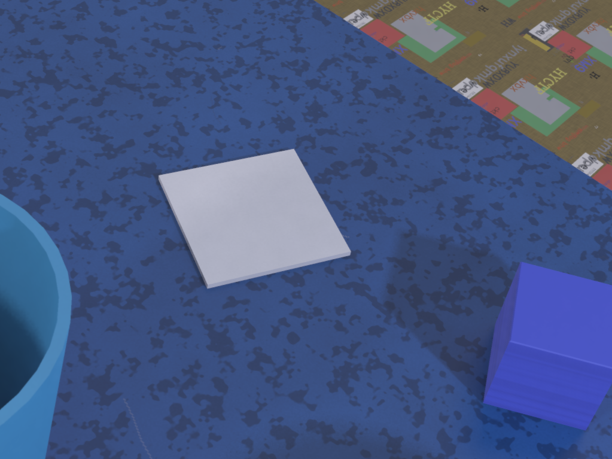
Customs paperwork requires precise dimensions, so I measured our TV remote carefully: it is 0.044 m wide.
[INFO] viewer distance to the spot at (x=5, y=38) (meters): 0.496
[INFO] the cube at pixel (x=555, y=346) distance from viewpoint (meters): 0.376
